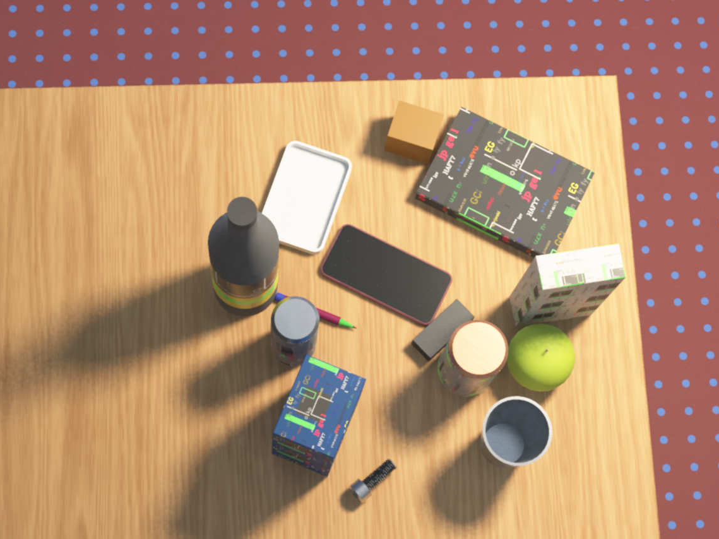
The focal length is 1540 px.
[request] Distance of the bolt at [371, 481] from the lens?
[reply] 175 centimeters
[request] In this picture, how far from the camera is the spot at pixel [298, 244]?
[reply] 182 centimeters
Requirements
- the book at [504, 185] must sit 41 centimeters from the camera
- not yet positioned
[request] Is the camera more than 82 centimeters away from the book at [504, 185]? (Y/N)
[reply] Y
